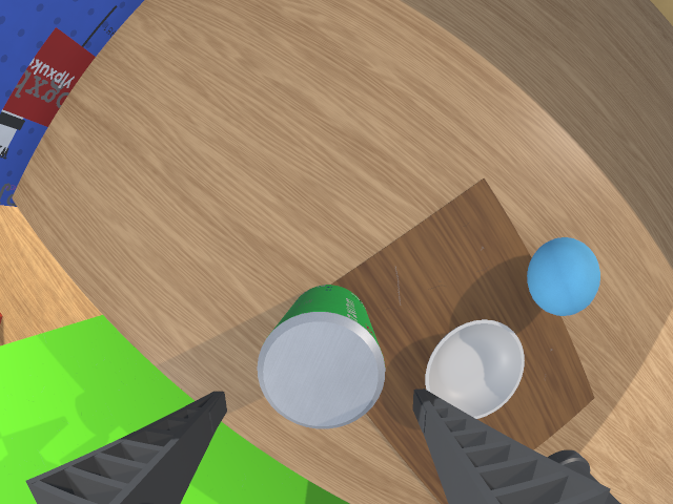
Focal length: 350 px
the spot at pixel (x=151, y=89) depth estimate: 286 mm.
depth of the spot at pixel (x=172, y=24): 284 mm.
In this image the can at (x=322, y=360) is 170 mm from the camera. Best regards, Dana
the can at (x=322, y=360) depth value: 170 mm.
